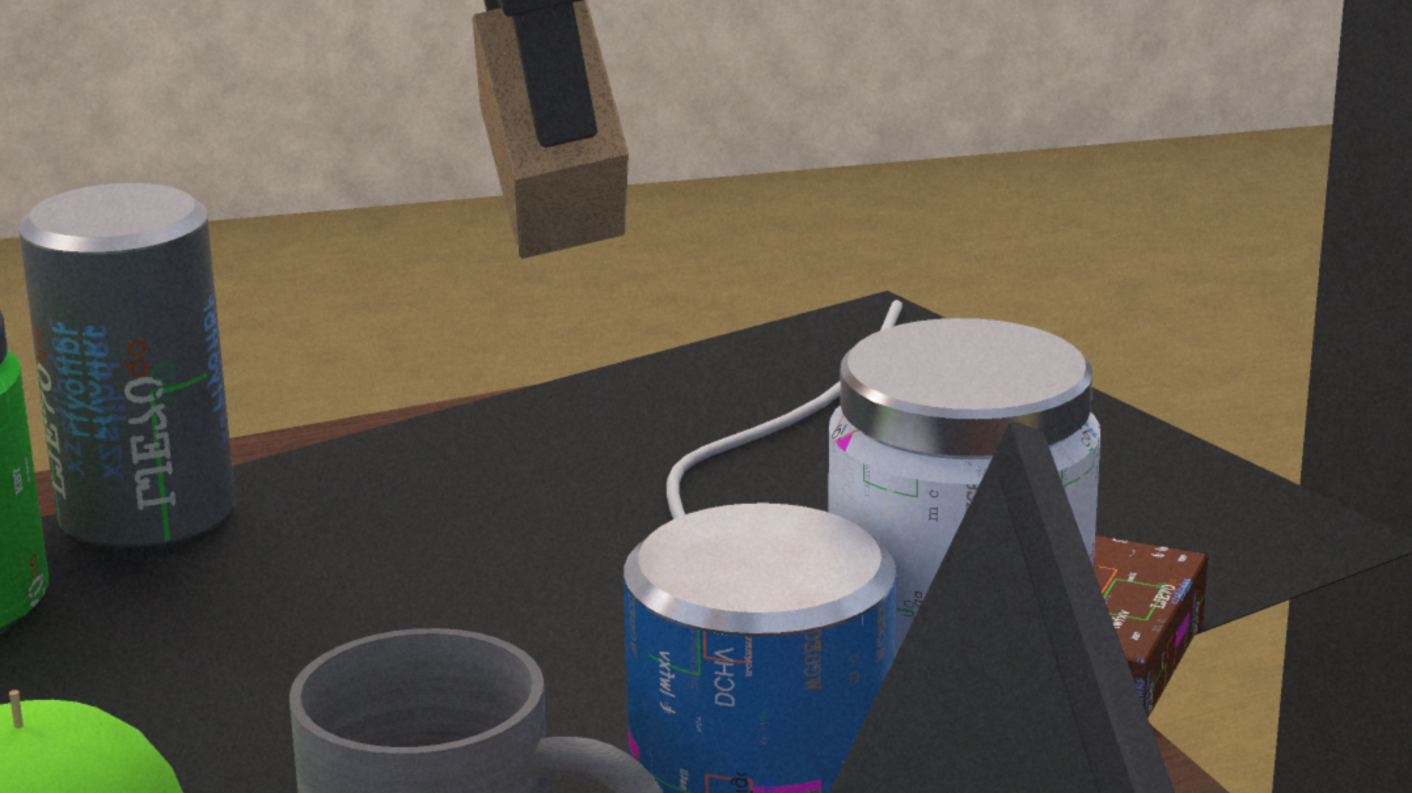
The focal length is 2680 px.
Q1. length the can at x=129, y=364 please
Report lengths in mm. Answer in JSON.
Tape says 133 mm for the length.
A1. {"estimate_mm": 133}

